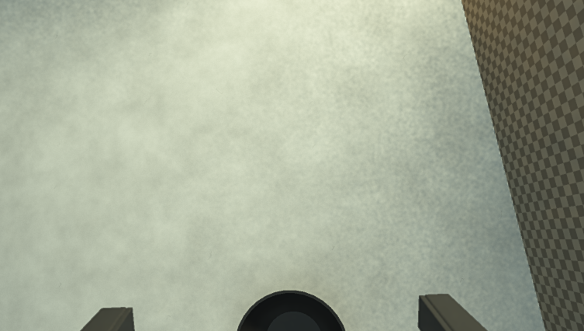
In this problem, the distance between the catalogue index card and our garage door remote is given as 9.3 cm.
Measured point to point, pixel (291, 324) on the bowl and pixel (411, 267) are 14.8 cm apart.
